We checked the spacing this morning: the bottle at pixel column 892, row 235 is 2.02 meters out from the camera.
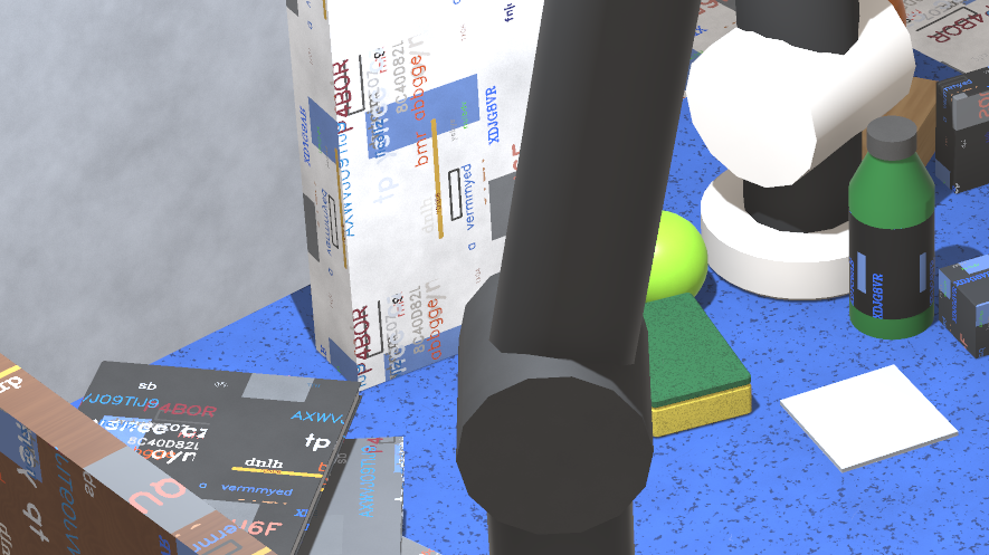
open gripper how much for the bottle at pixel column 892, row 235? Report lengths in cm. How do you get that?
Distance ≈ 202.0 cm (given)
Opposite edges: (849, 227), (934, 227)
Size in pixels = 934 − 849 = 85 px
Focal length ≈ 4060 px
Real size = distance × size in pixels / focal length = 202.0 × 85 / 4060 = 4.2 cm
